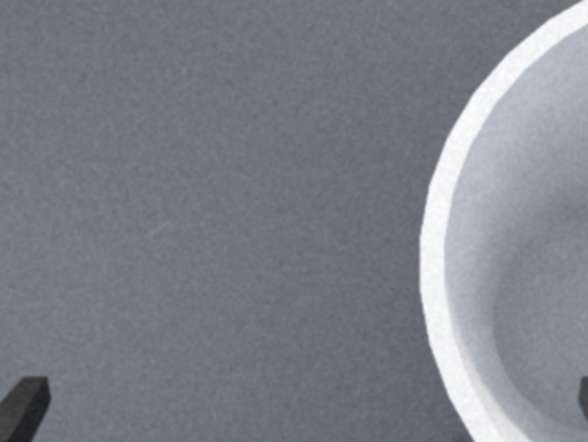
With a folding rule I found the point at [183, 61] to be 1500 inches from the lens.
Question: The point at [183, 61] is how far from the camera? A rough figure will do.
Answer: About 8 inches, going by the photo. Is 1500 inches a typo?

